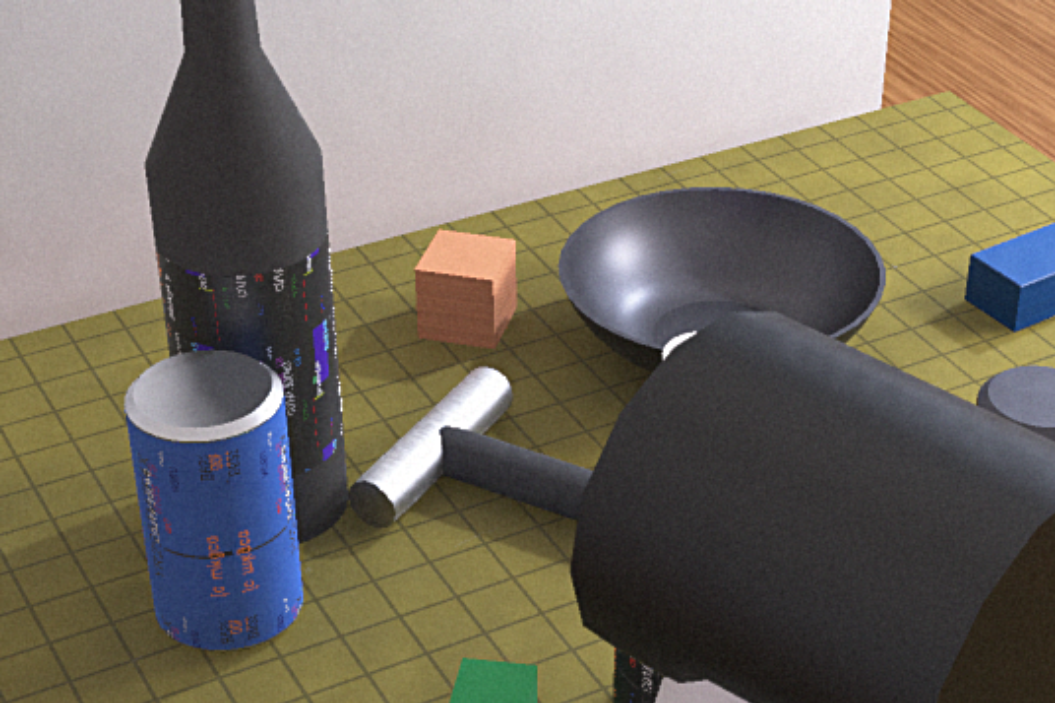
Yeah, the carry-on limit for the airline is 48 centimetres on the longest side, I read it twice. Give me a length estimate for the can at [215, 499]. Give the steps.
Depth ≈ 94.2 cm
Opposite edges: (197, 351), (235, 649)
Apparent size = √((235 - 197)² + (649 - 351)²) = 300 px
Focal length ≈ 2170 px
Physical size = depth × apparent size / focal length = 94.2 × 300 / 2170 = 13.0 cm
